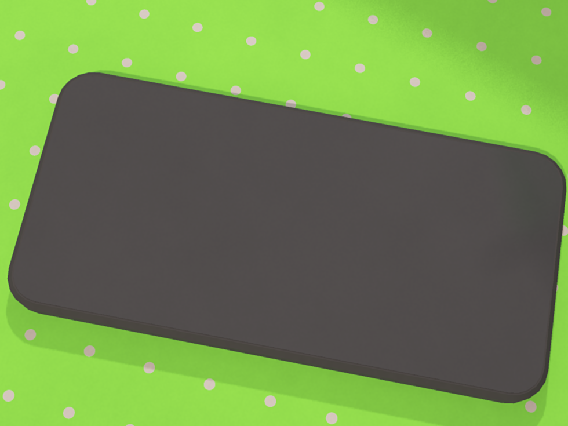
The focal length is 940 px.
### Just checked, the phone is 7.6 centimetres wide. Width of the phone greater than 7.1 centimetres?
Yes.

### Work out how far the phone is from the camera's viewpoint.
27.5 centimetres.

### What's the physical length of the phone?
15.6 centimetres.

